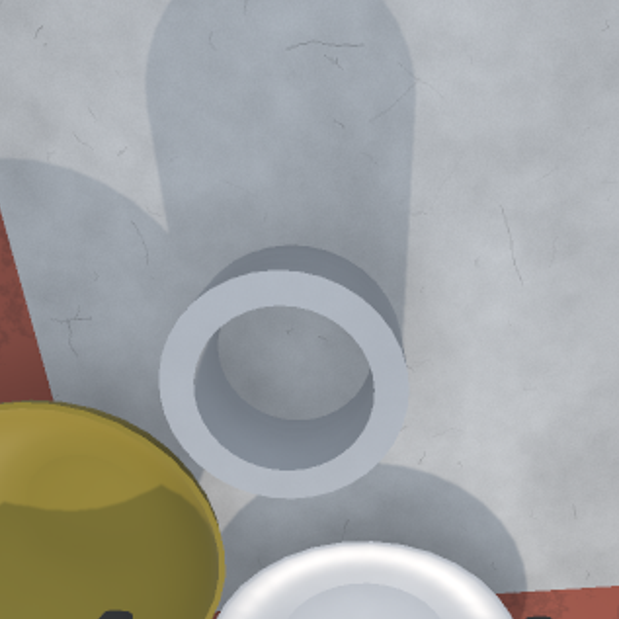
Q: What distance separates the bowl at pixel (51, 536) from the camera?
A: It's about 35.2 cm away.
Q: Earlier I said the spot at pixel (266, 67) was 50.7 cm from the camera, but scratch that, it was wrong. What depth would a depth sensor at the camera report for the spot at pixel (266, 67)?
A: It's about 27.6 cm away.
